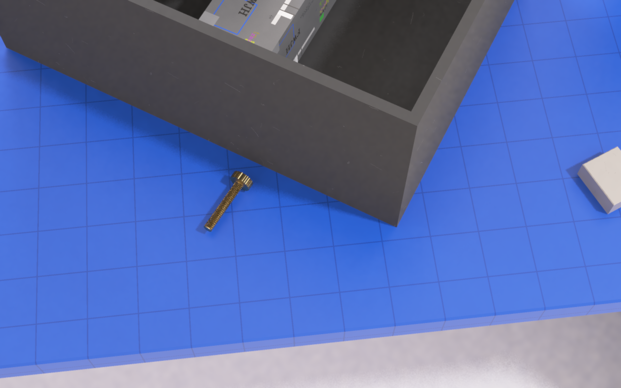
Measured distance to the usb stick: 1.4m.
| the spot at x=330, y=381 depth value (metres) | 1.631 |
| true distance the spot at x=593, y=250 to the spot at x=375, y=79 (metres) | 0.243 |
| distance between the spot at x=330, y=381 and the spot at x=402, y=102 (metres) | 0.895 |
